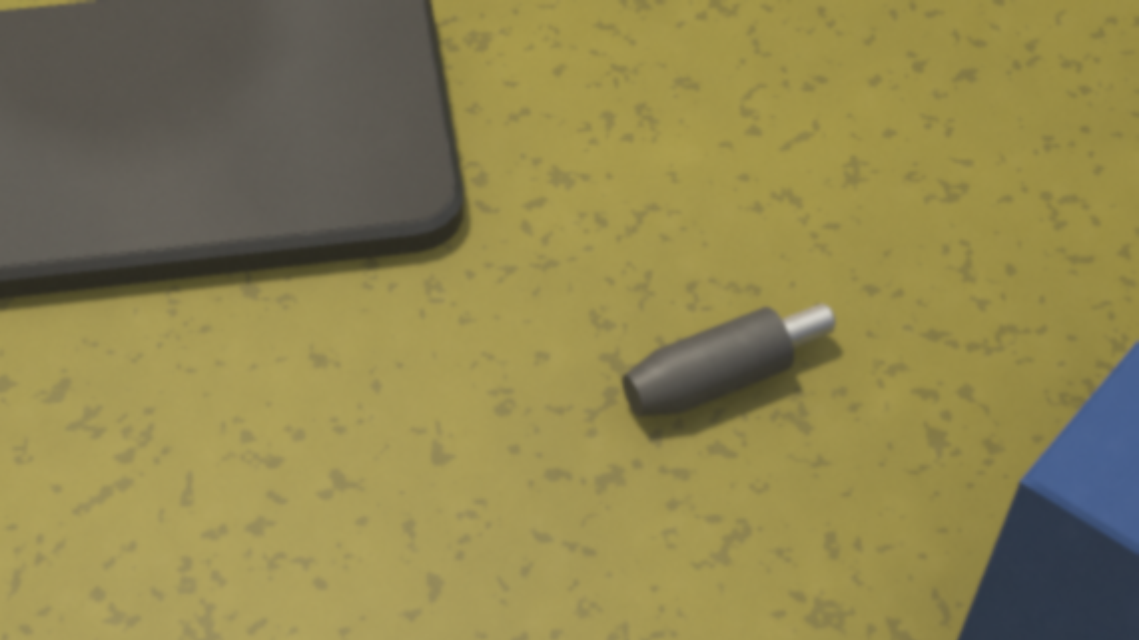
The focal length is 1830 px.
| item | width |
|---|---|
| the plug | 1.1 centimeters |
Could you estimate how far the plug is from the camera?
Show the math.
Physical size = 1.1 cm (given)
Endpoints: (717, 325), (742, 387)
Size in the image = √((742 - 717)² + (387 - 325)²) = 67 px
Distance = focal length × physical size / size in the image = 1830 × 1.1 / 67 = 30.0 cm
